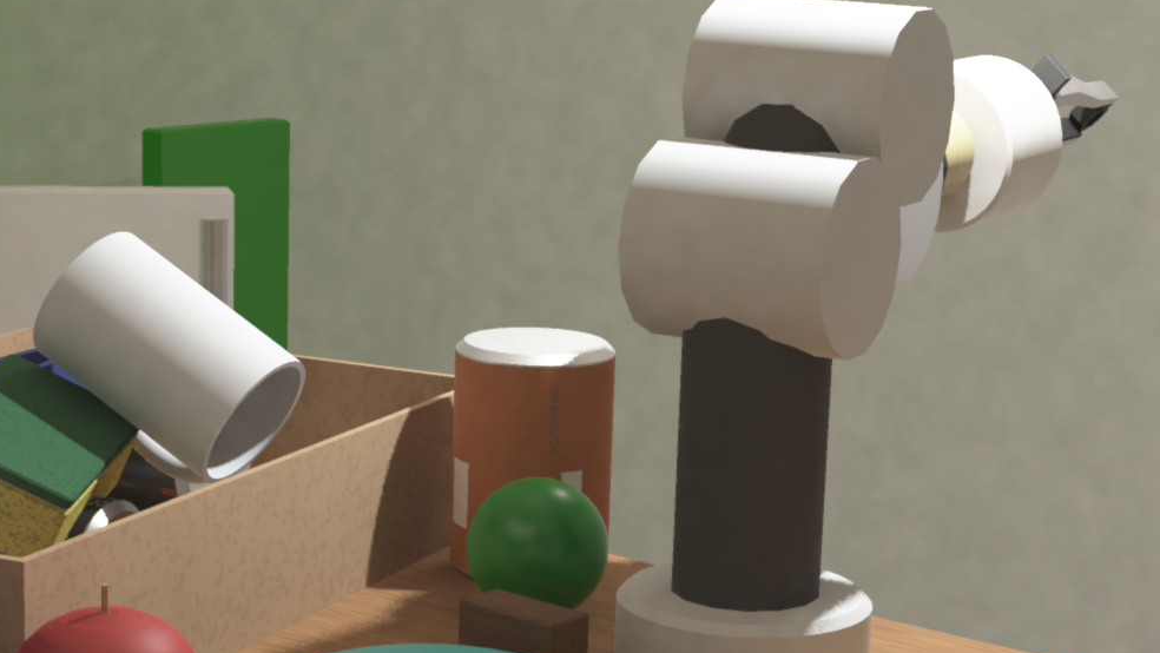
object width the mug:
64 millimetres.
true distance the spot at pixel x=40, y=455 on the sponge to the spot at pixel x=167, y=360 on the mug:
67 millimetres.
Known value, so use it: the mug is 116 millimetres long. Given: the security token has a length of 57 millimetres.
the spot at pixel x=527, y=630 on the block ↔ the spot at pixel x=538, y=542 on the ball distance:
81 millimetres.
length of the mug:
116 millimetres.
